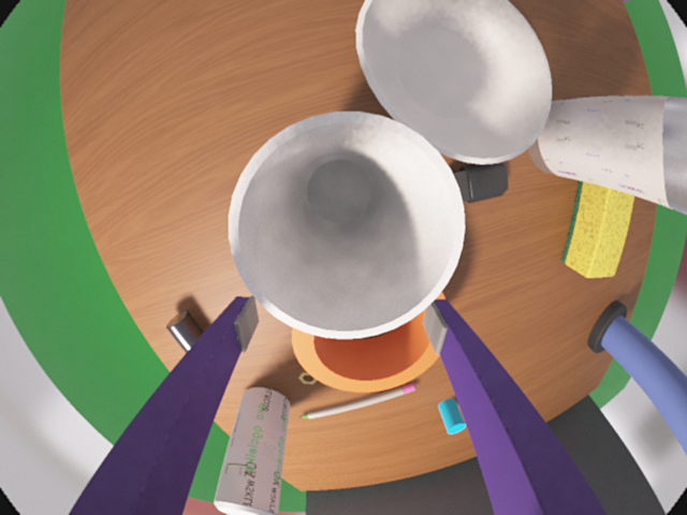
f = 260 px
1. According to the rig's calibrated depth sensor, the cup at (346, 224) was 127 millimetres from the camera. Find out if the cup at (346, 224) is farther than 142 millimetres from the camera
No.
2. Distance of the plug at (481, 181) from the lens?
Roughly 116 millimetres.
